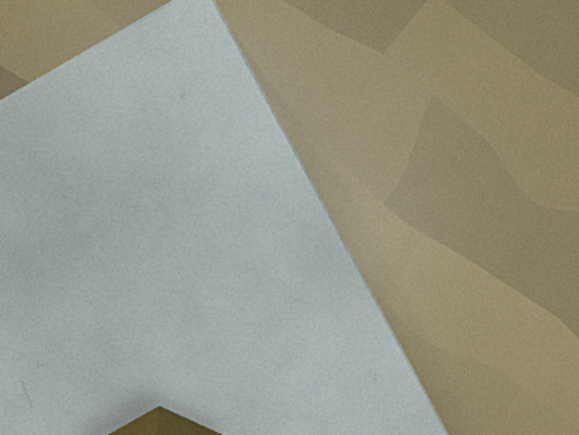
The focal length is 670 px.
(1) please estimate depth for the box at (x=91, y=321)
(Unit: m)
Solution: About 0.188 m from the camera.
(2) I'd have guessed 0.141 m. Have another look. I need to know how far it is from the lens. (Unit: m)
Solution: Looks like 0.188 m.
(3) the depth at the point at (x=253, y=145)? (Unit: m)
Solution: Roughly 0.181 m from the viewpoint.
